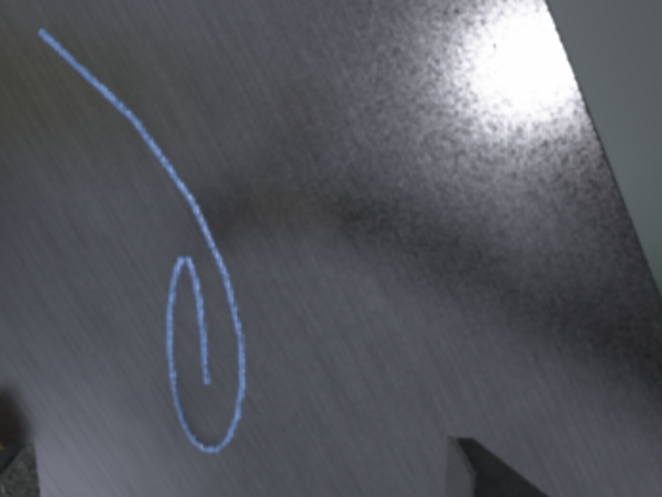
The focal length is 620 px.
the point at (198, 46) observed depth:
270 mm.
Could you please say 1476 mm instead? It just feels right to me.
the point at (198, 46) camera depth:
270 mm.
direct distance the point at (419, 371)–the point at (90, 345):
163 mm.
